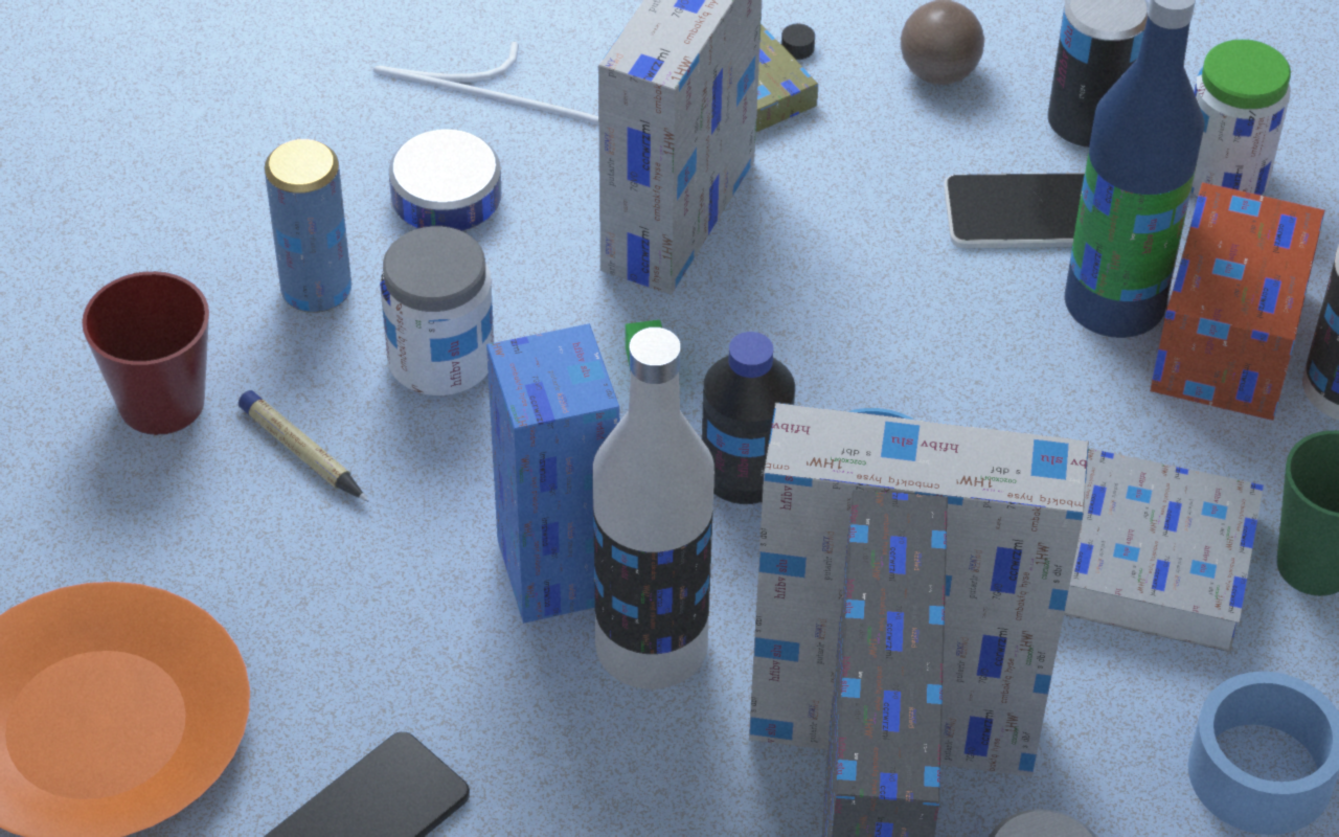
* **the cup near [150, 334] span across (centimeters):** 9
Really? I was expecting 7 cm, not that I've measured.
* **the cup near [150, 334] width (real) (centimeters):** 9
